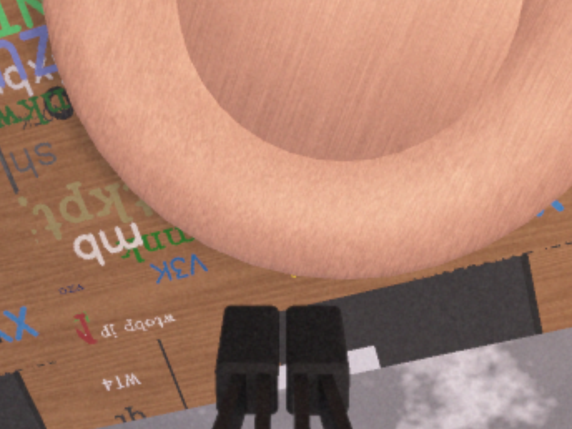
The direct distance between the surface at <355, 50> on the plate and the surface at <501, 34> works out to 5.9 cm.
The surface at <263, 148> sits 31.5 cm from the camera.
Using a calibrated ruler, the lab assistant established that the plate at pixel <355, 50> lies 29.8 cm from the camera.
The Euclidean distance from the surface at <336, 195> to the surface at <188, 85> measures 8 cm.
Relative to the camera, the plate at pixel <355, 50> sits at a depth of 29.8 cm.
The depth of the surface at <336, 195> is 31.8 cm.
